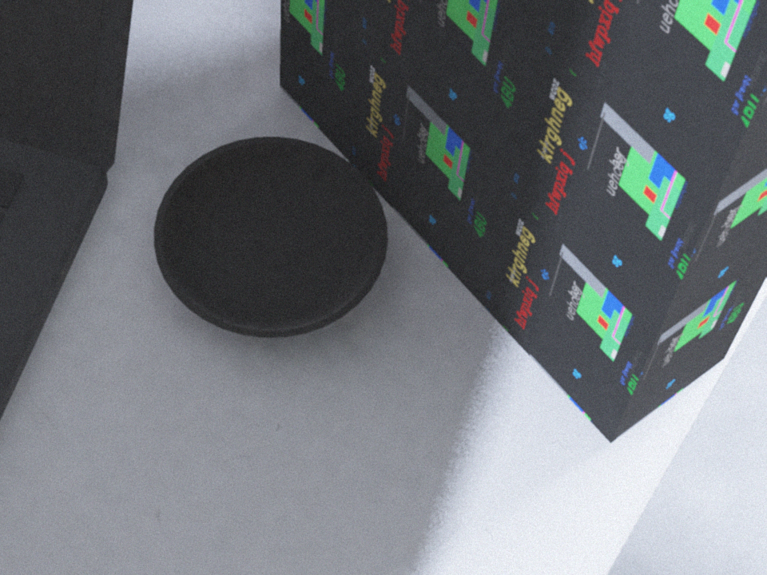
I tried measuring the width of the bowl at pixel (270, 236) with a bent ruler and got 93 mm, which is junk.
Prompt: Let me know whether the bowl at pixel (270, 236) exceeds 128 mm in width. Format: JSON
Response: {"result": false}

